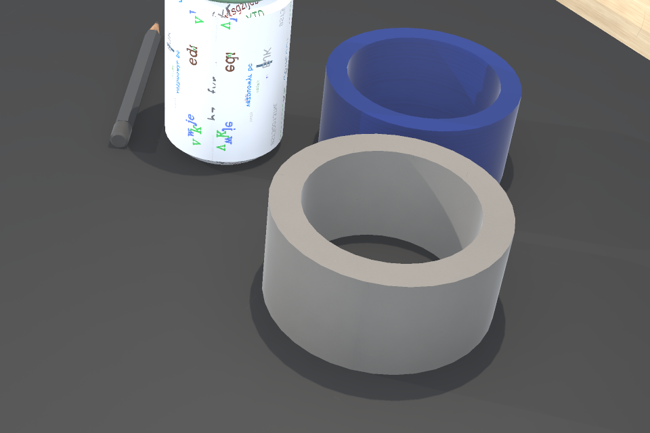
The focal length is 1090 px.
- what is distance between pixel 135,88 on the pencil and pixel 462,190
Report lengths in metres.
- 0.199m.
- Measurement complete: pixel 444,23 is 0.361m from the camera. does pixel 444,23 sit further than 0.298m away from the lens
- Yes.
